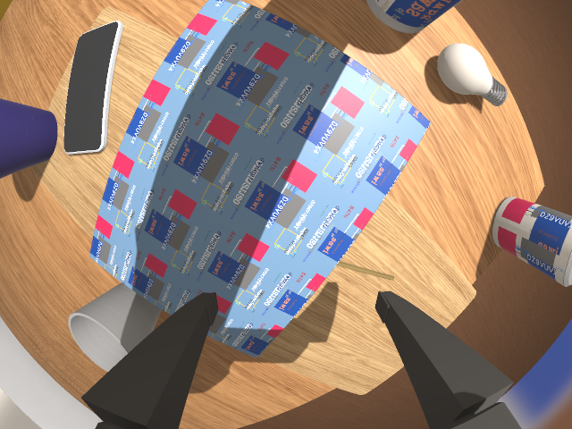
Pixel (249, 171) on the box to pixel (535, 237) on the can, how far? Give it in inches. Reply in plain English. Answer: Straight line: 10.8 inches.
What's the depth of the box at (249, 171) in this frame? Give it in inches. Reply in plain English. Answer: Looks like 5.9 inches.
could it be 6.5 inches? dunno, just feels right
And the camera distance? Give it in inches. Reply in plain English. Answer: Roughly 5.9 inches from the viewpoint.
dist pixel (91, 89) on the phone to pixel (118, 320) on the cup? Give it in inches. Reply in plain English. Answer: 8.7 inches
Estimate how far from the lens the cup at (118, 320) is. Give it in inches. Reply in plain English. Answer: It's about 6 inches away.
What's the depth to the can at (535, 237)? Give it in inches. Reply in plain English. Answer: Estimated at 5.5 inches.
